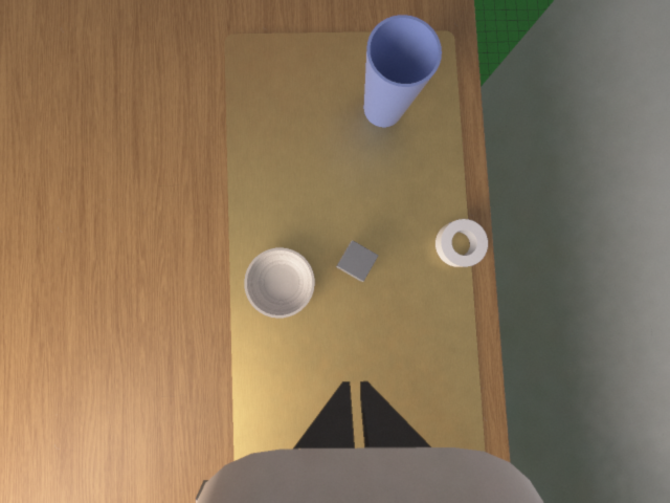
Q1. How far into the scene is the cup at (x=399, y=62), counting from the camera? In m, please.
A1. ~0.363 m

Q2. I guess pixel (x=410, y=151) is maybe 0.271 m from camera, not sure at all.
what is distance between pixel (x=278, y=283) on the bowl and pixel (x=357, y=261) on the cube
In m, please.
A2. ~0.103 m

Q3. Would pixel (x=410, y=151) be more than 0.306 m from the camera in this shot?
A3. yes

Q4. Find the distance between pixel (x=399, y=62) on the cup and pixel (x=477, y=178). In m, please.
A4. ~0.175 m

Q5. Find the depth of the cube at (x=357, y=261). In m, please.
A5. ~0.363 m

